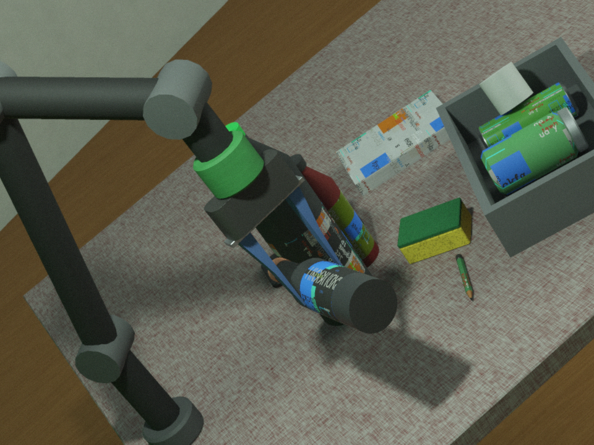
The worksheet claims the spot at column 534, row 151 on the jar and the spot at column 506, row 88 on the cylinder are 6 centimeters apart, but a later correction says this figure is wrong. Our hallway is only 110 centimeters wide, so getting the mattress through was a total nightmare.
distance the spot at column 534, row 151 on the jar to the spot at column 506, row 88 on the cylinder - 12 centimeters
